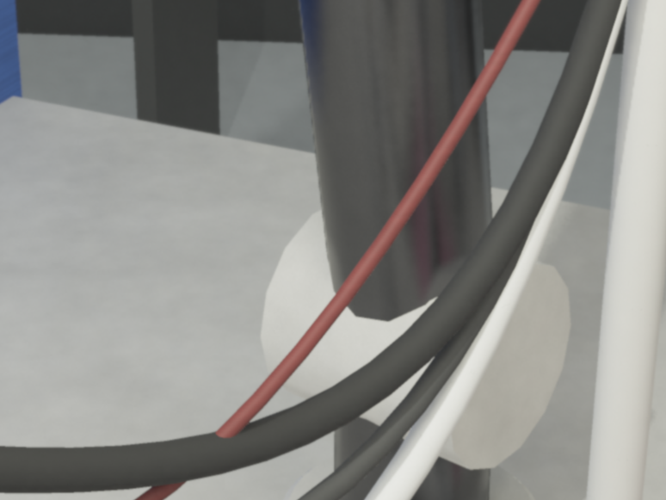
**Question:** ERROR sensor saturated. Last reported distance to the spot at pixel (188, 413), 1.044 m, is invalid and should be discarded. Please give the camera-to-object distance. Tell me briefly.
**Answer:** Seen from the camera, the spot at pixel (188, 413) lies at a depth of 1.004 m.

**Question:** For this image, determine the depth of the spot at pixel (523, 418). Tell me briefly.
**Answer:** The distance from the camera to the spot at pixel (523, 418) is 0.814 m.

